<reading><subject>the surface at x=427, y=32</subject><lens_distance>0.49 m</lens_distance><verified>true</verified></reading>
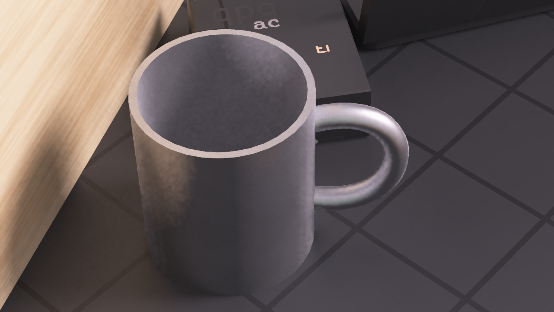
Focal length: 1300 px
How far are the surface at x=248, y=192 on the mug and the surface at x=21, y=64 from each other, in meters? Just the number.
0.08
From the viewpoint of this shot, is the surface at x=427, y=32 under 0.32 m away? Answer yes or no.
No
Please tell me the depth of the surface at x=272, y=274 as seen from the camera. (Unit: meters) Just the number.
0.41
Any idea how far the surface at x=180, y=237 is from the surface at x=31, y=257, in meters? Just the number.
0.06
